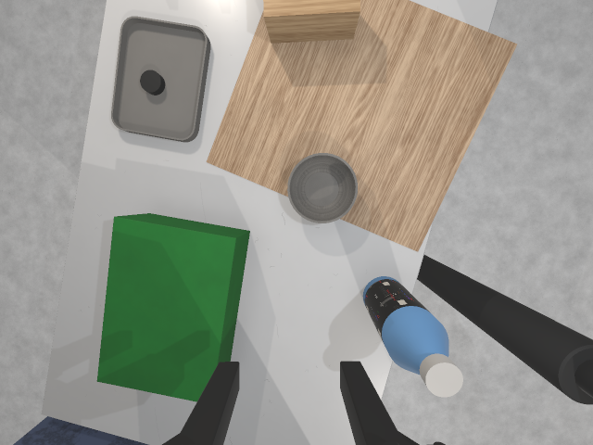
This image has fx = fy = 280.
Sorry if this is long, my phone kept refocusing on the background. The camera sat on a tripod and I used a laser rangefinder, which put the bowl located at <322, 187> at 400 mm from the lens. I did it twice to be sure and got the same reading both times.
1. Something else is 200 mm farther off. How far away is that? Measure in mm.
600 mm
